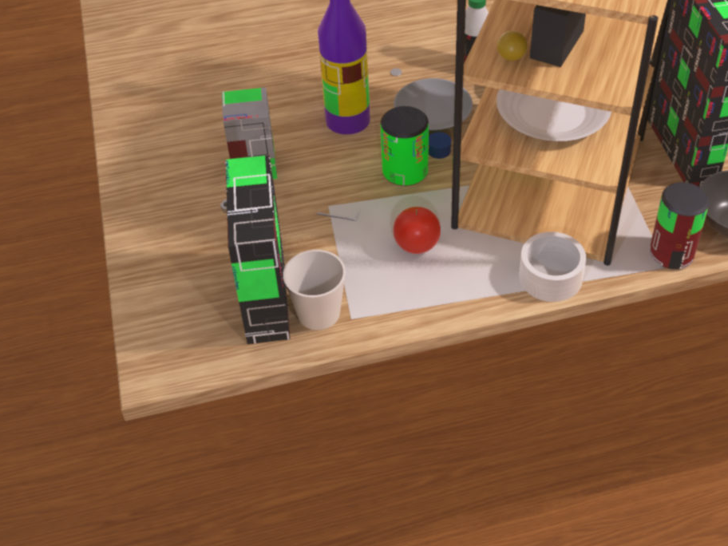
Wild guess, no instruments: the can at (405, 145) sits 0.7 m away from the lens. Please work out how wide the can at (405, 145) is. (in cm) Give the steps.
Depth: about 162.2 cm
Edges: (381, 146), (428, 146)
Apparent size = 428 - 381 = 47 px
Focal length: about 1050 px
Physical size = depth * apparent size / focal length = 162.2 * 47 / 1050 = 7.3 cm
